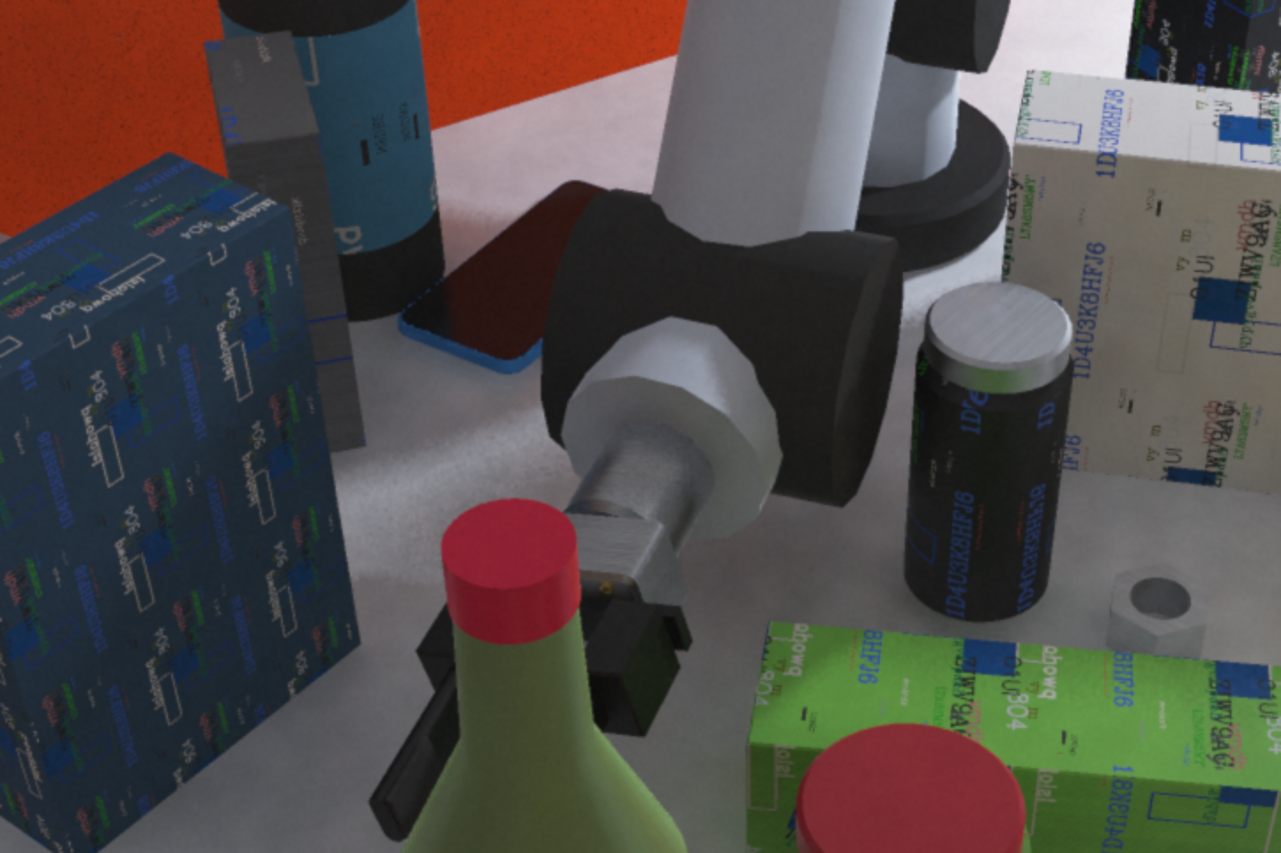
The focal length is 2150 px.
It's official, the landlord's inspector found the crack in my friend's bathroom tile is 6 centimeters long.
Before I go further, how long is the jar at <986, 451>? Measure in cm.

14.1

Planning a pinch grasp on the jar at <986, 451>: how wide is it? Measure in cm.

5.9

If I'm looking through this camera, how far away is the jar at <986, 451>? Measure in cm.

82.6

